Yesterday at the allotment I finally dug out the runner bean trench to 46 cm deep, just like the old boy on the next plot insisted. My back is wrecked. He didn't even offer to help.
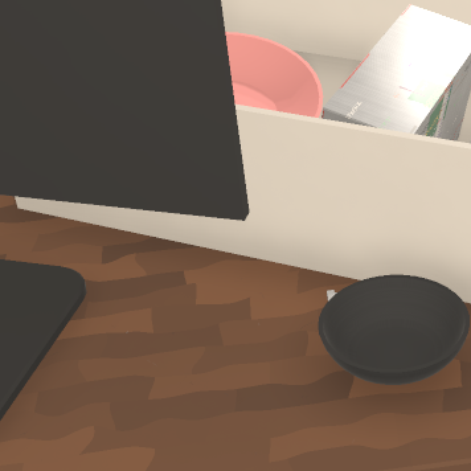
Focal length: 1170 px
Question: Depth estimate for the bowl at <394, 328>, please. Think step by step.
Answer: Physical size ≈ 9.1 cm
Edge pixels: (319, 330), (467, 330)
Size in the image = 467 - 319 = 148 px
Depth = focal length × physical size / size in the image = 1170 × 9.1 / 148 = 71.9 cm
